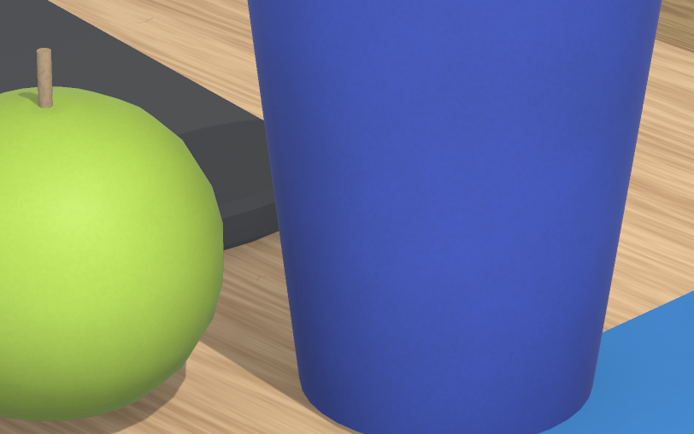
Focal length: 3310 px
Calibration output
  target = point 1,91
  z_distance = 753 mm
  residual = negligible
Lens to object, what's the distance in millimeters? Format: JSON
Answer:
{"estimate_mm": 753}
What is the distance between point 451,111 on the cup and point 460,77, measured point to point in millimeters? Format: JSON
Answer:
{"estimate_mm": 7}
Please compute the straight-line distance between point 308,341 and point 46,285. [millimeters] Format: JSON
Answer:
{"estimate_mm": 58}
